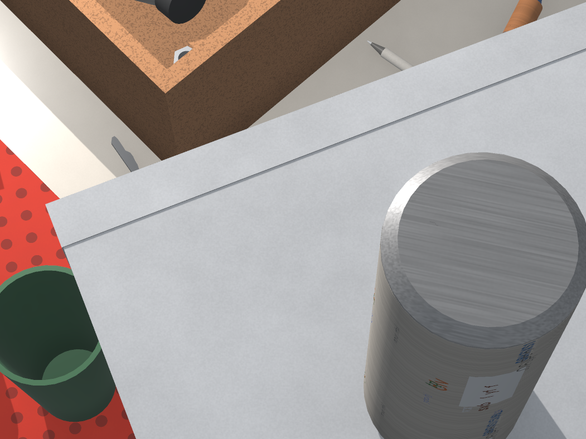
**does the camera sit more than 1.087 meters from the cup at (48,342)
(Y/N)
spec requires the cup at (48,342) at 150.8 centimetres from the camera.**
N.

